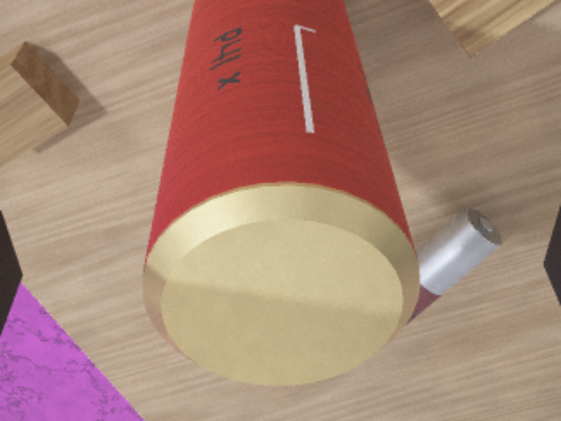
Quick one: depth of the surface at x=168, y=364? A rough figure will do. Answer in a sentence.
The depth at the surface at x=168, y=364 is 34 cm.
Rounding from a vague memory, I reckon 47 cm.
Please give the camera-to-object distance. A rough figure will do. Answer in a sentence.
Along the camera's viewing axis, the surface at x=168, y=364 is 34 cm out.
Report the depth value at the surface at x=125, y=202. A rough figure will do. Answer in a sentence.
Along the camera's viewing axis, the surface at x=125, y=202 is 28 cm out.
